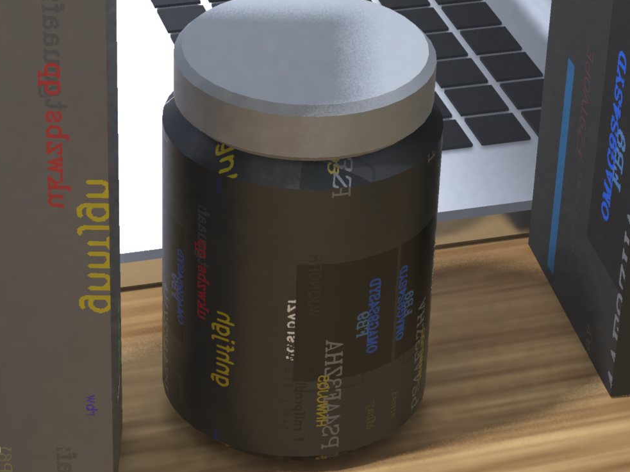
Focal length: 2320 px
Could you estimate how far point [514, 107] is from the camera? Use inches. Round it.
29

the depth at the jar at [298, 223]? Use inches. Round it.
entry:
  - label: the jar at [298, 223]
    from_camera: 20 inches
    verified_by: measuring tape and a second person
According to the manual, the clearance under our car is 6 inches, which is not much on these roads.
20

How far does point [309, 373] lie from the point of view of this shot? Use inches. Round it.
21

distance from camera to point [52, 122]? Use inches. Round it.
19

